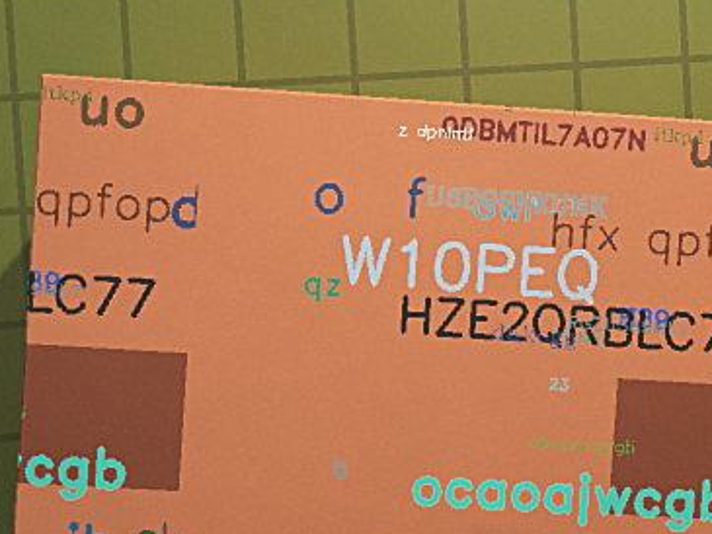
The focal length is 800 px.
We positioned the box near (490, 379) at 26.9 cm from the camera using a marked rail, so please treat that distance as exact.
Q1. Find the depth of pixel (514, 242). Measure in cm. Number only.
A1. 26.5

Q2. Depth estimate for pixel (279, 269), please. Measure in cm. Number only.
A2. 26.3

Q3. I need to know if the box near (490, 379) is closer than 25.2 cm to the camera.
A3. no

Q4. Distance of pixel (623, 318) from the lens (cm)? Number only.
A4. 26.8

